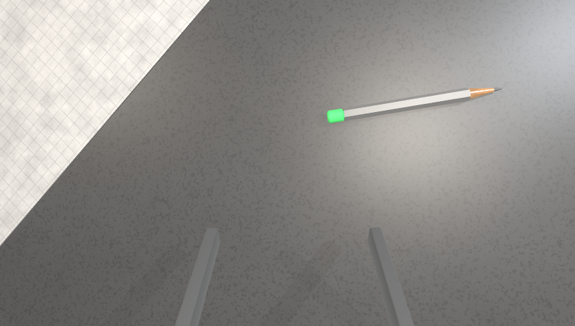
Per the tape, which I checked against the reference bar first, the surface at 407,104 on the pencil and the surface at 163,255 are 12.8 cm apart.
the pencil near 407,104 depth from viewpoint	13.3 cm
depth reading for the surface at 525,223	13.3 cm
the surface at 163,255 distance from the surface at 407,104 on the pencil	12.8 cm
